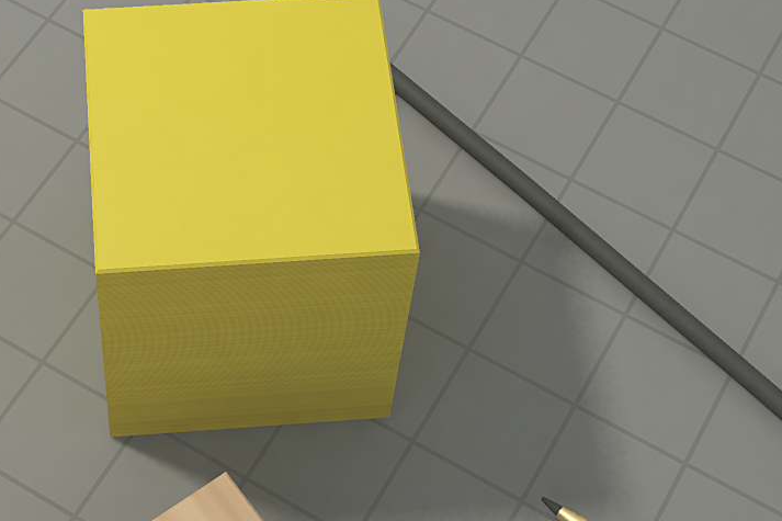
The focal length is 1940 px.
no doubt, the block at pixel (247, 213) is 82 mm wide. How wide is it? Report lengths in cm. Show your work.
True size = 8.2 cm (given)
Answer: 8.2 cm
